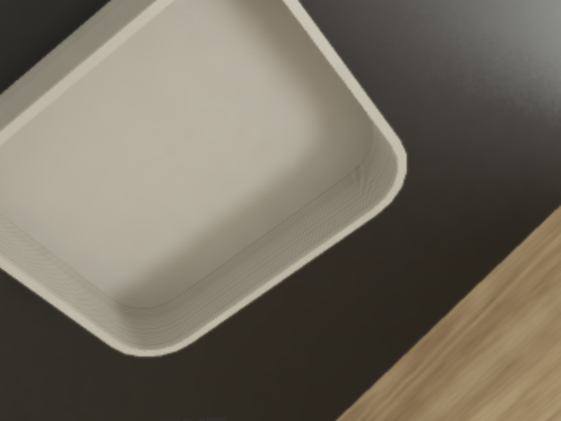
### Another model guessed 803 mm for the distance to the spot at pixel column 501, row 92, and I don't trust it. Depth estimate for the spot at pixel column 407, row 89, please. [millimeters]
I'd say 488 mm.

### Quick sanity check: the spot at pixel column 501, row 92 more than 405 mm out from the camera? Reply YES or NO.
YES

